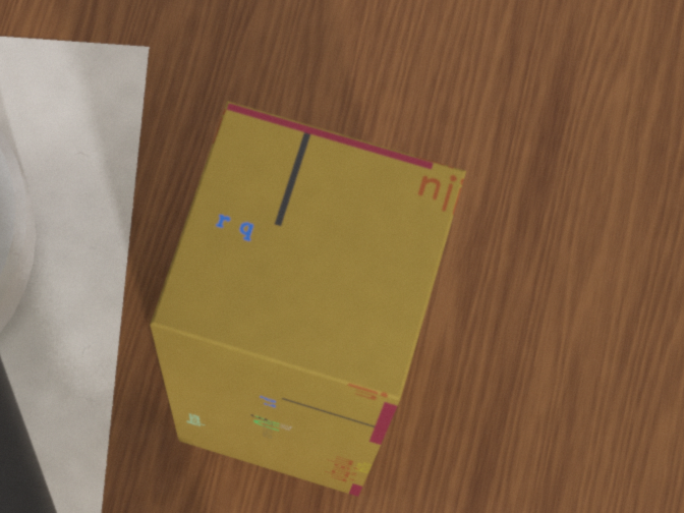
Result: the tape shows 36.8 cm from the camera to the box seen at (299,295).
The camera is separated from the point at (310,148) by 37.9 cm.
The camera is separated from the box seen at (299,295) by 36.8 cm.
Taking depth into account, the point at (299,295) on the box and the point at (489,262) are 17.4 cm apart.
